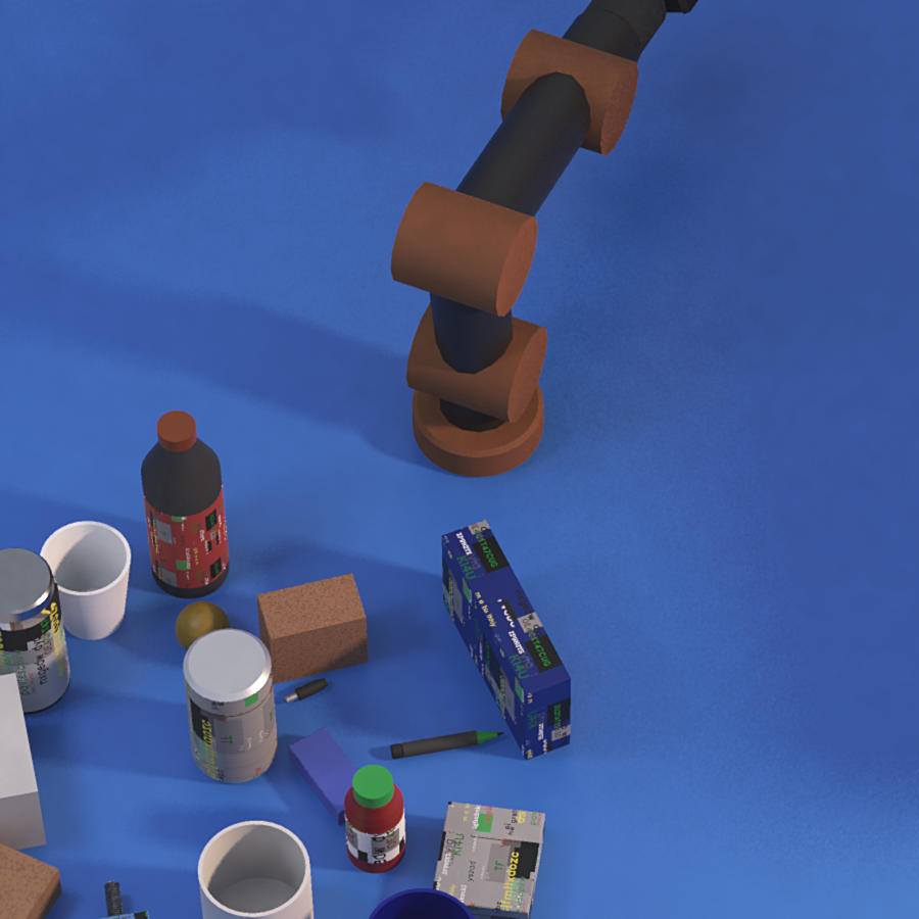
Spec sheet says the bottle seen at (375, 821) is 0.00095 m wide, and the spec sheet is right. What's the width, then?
0.00095 m can't be right. It looks like about 0.04 m.
